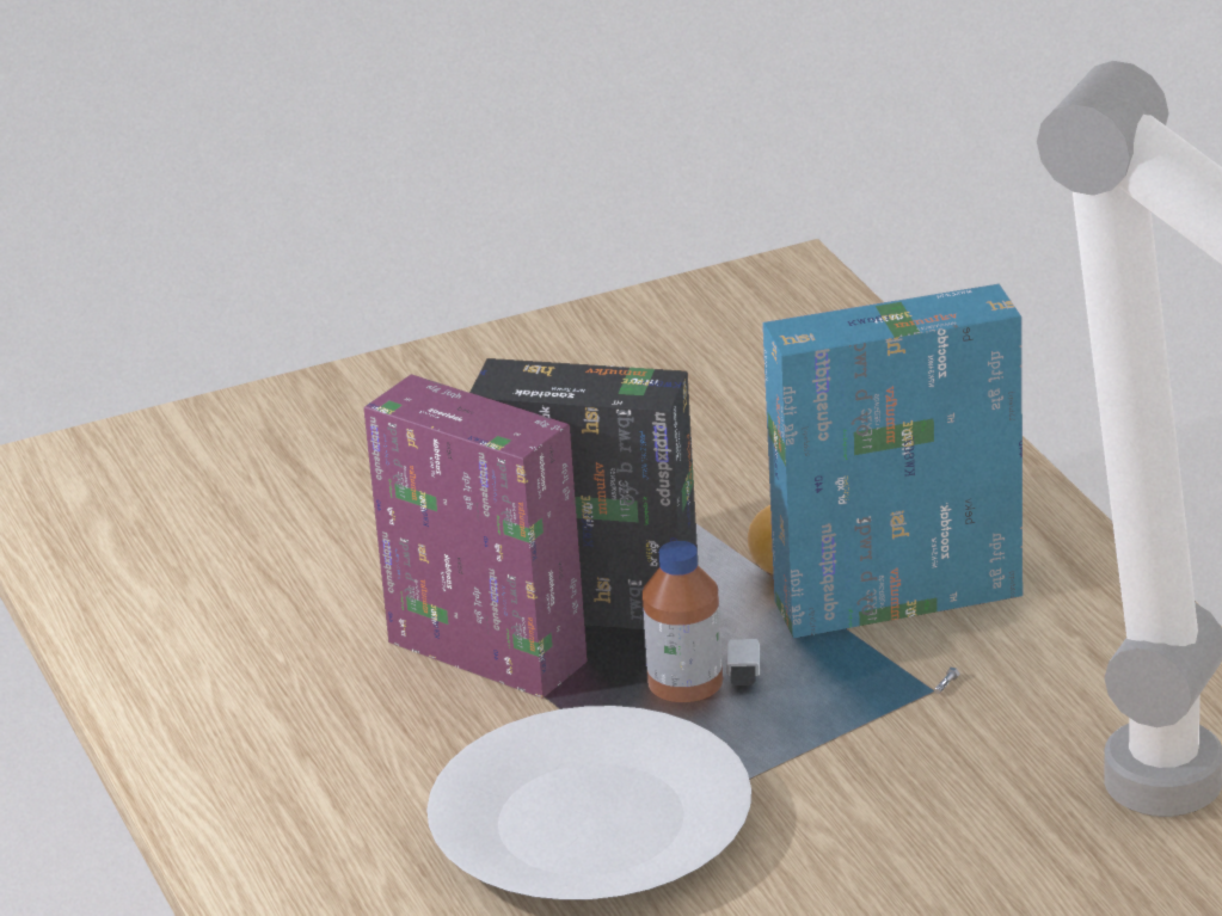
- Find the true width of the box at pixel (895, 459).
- approx. 21 cm
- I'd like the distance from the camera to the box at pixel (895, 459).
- approx. 308 cm
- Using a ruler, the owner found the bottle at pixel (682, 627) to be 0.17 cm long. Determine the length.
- 0.17 cm can't be right. It looks like about 13 cm.
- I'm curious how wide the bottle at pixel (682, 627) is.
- approx. 6 cm
